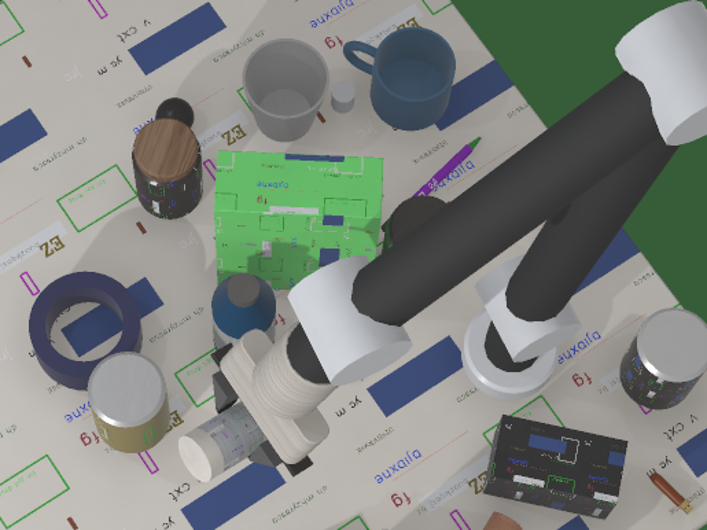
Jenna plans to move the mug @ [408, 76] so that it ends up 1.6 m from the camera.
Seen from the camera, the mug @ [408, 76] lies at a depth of 2.2 m.
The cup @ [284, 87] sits 2.2 m from the camera.
